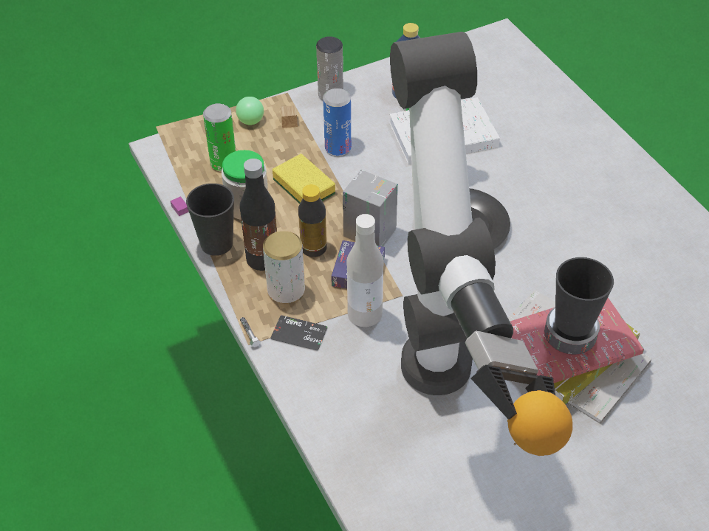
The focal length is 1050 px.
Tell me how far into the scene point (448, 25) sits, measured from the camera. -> Around 3.58 m.
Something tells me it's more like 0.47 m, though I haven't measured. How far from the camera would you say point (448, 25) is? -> Around 3.58 m.
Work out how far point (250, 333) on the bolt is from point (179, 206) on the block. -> Around 0.34 m.
